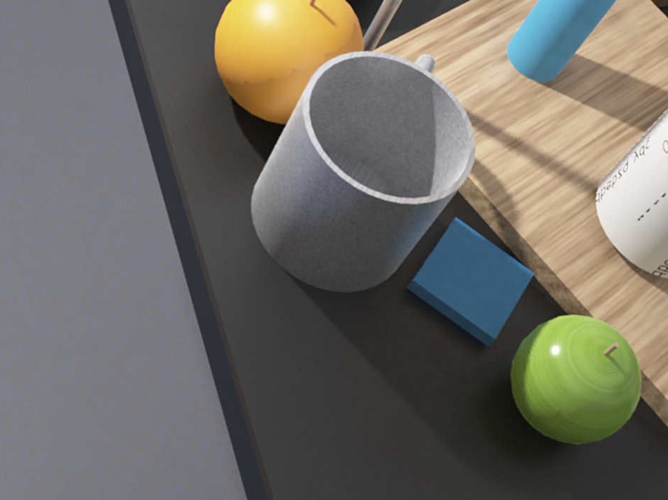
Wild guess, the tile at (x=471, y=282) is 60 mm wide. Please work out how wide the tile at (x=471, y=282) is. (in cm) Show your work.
Depth ≈ 65.2 cm
Endpoints: (431, 252), (511, 310)
Apparent size = √((511 - 431)² + (310 - 252)²) = 99 px
Focal length ≈ 1230 px
Physical size = depth × apparent size / focal length = 65.2 × 99 / 1230 = 5.2 cm
